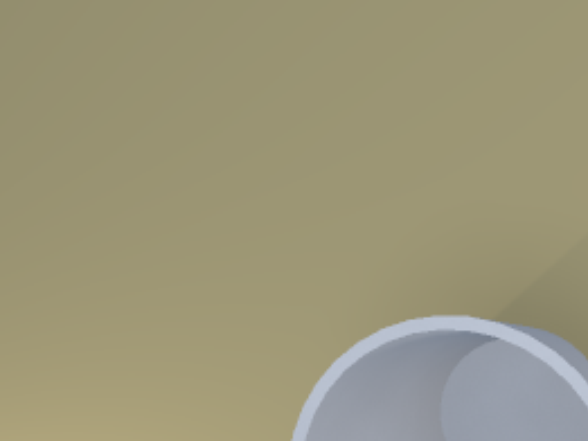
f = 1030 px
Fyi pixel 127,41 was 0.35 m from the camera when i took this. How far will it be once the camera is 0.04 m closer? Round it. Going by the figure you gave, it's 0.31 m.
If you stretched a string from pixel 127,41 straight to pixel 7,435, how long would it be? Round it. 0.14 m
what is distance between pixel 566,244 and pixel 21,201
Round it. 0.19 m
